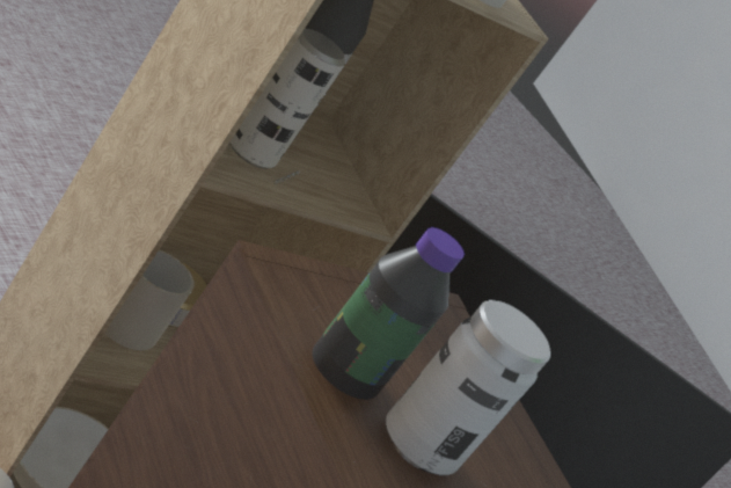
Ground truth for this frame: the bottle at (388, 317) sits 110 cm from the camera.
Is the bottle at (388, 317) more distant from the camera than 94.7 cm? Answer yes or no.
Yes
